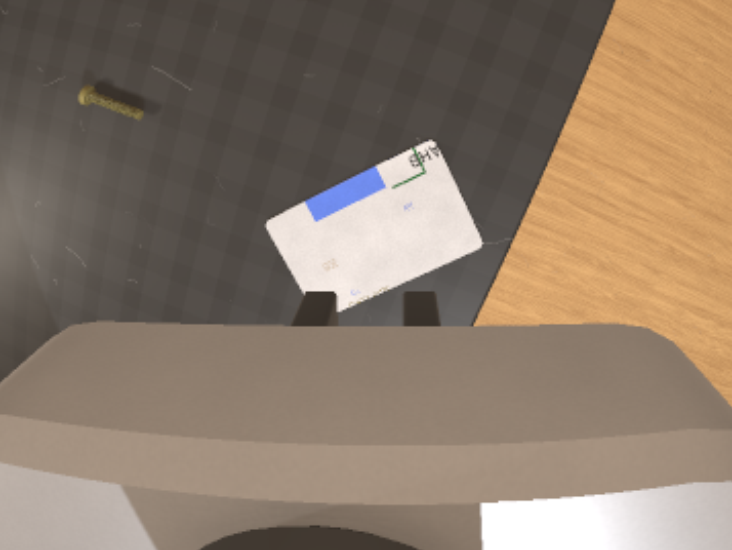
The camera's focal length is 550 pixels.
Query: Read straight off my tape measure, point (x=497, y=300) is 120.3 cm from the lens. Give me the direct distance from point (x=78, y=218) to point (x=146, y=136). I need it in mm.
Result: About 78 mm.
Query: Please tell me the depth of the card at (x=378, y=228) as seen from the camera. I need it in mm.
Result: About 318 mm.
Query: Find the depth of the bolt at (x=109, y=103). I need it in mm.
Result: About 298 mm.
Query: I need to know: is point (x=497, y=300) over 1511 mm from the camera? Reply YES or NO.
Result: NO.
